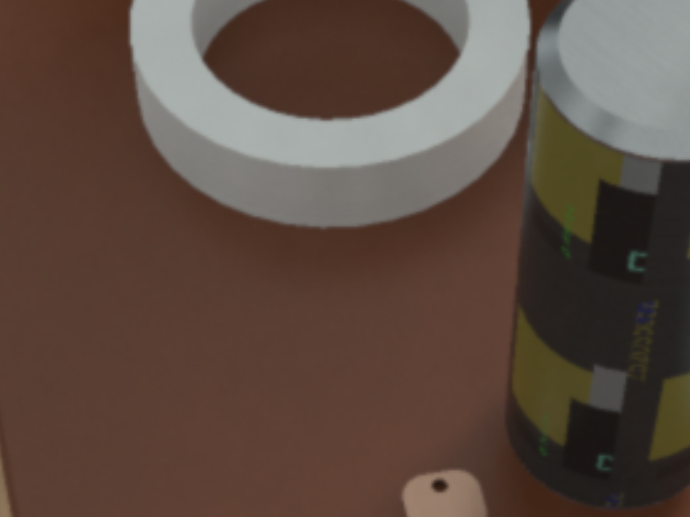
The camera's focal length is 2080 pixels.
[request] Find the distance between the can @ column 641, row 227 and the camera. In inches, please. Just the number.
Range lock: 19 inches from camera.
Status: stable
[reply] 19
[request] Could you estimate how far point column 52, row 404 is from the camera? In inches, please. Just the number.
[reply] 24
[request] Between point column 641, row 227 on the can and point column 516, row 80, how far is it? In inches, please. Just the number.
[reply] 7
